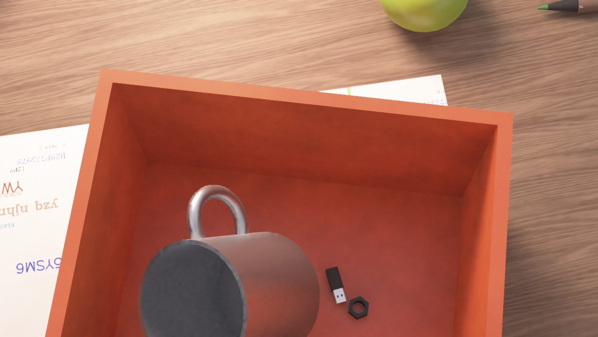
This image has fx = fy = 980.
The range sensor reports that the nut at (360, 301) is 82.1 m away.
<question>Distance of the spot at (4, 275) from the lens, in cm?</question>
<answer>84 cm</answer>
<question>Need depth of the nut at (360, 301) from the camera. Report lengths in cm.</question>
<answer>About 82.1 cm, going by the photo. Is 82.1 m a typo?</answer>
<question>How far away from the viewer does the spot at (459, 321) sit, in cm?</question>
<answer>78.4 cm</answer>
